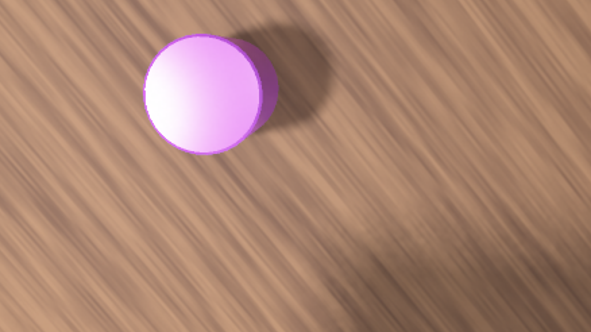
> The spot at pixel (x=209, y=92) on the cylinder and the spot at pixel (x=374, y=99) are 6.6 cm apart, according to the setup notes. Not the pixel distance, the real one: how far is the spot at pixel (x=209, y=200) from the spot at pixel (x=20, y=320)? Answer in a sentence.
The spot at pixel (x=209, y=200) and the spot at pixel (x=20, y=320) are 8.1 cm apart.
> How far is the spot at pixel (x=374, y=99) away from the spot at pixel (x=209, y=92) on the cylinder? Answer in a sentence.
The direct distance between the spot at pixel (x=209, y=92) on the cylinder and the spot at pixel (x=374, y=99) works out to 6.6 cm.
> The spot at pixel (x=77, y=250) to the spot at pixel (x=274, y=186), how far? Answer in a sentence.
The spot at pixel (x=77, y=250) and the spot at pixel (x=274, y=186) are 7.3 cm apart.
